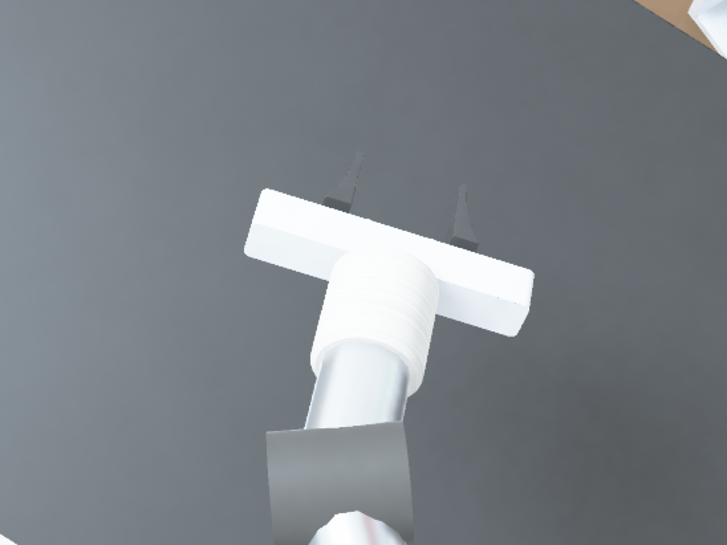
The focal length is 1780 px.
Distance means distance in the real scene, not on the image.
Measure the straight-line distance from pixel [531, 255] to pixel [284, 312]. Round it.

16 centimetres.

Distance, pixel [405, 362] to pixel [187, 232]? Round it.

30 centimetres.

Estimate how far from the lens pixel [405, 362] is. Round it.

84 centimetres.

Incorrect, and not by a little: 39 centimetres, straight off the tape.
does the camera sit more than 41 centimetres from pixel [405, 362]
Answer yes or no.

No.

